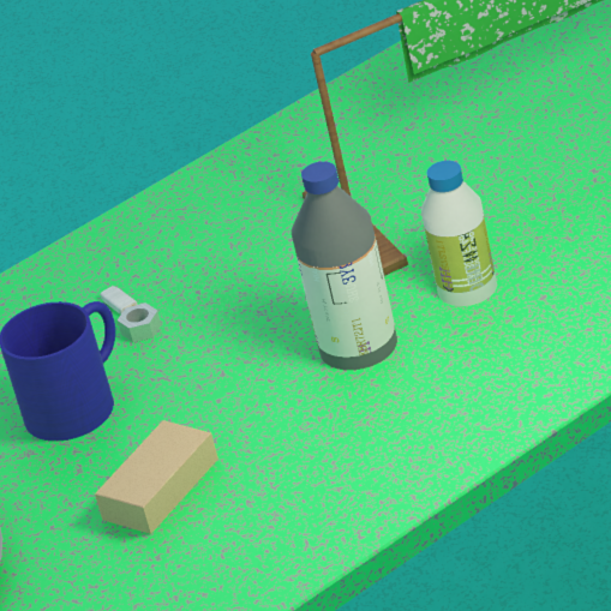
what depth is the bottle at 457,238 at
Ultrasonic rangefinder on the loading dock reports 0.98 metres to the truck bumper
2.59 metres
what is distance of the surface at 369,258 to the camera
2.54 metres
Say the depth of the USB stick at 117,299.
2.73 metres
